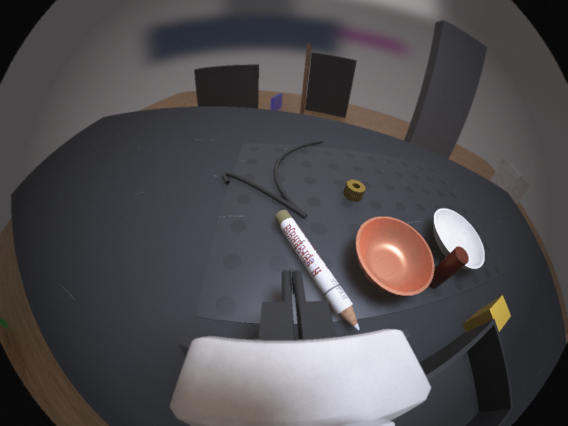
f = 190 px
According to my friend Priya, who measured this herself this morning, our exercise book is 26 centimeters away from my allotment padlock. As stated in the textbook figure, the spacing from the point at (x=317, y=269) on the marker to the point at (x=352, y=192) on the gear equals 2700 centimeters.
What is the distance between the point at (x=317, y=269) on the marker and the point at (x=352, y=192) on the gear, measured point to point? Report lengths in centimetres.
That 2700 centimeters doesn't fit this picture. I'd estimate 11.9 centimeters.
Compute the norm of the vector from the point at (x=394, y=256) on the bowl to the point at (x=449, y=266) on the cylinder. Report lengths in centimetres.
Roughly 6.1 centimeters.
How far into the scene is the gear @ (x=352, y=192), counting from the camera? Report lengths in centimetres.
22.9 centimeters or so.
